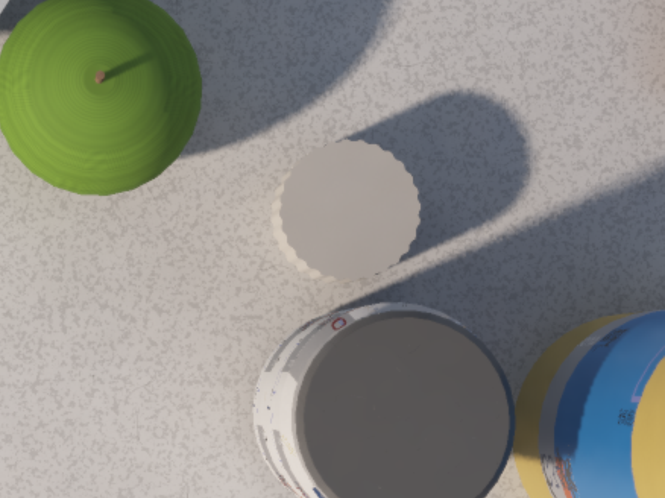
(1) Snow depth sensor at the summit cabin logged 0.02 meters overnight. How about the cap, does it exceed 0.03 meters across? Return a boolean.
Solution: true
